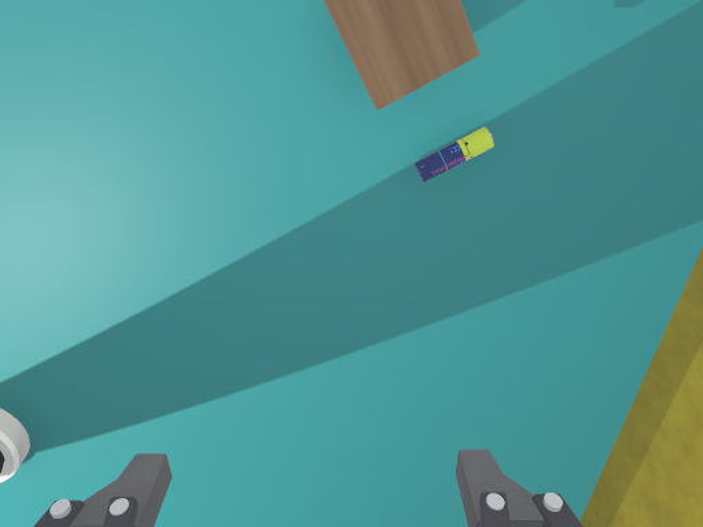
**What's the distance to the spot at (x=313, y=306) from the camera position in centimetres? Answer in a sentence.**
The camera is 37 centimeters from the spot at (x=313, y=306).

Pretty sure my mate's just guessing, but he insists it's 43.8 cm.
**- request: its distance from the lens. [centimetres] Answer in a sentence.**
The depth is 37 centimeters.

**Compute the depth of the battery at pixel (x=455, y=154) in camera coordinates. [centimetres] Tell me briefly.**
Roughly 30.4 centimeters from the viewpoint.

